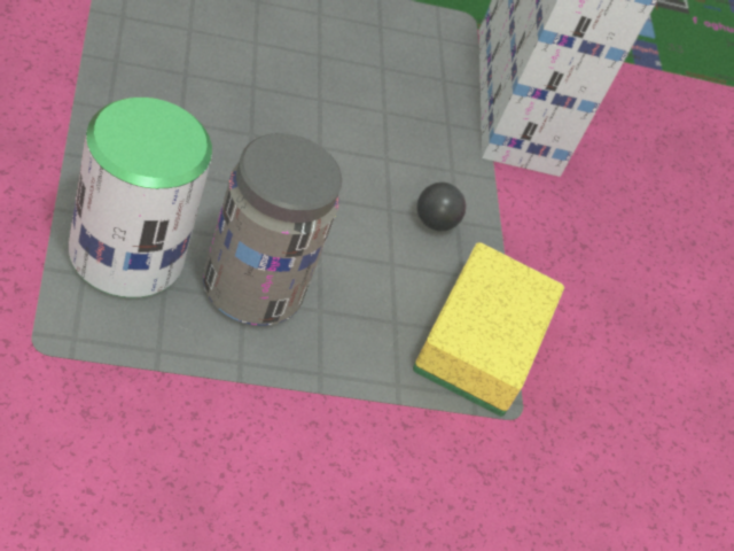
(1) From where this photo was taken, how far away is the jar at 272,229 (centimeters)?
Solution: 76.7cm
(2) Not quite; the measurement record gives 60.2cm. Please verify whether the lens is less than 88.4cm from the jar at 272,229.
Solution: Yep
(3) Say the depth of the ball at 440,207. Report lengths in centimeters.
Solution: 71.8cm
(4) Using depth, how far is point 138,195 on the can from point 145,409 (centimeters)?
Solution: 10.1cm
